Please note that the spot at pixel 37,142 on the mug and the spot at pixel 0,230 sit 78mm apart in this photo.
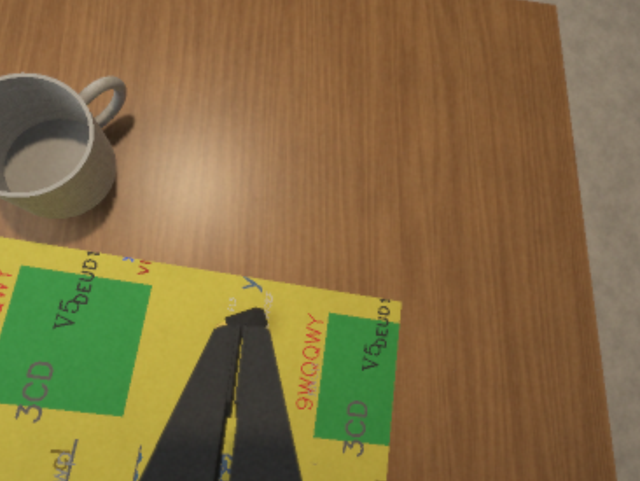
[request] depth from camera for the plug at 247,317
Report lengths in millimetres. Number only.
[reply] 372
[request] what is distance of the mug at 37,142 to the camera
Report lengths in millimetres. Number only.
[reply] 354
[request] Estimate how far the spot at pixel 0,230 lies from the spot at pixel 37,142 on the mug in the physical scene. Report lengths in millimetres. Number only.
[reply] 78
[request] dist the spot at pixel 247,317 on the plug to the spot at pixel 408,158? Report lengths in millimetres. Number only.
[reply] 221
